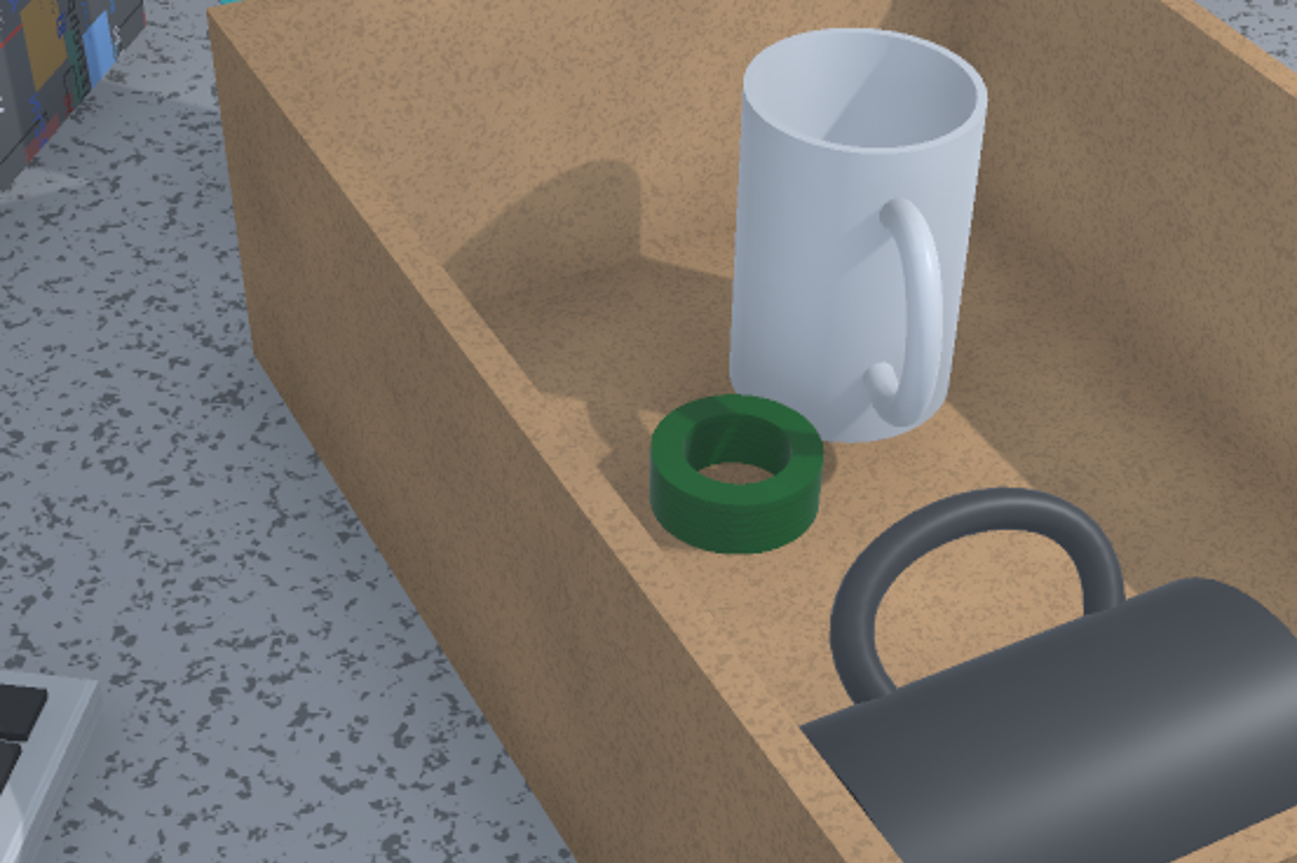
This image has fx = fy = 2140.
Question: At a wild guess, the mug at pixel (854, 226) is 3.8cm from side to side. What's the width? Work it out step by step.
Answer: Distance from the camera ≈ 62.6 cm
Opposite edges: (736, 225), (968, 245)
Size in the image = sqrt((968 - 736)^2 + (245 - 225)^2) = 233 px
Real size = distance from the camera * size in the image / focal length = 62.6 * 233 / 2140 = 6.8 cm
